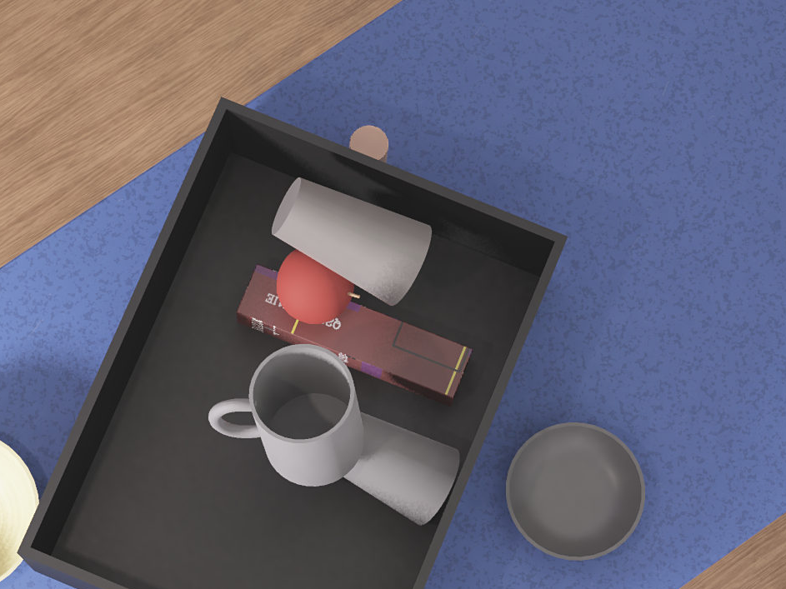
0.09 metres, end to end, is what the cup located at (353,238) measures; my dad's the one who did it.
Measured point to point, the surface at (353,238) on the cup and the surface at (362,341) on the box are 0.09 metres apart.
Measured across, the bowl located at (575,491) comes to 0.08 metres.
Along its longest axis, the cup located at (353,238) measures 0.09 metres.
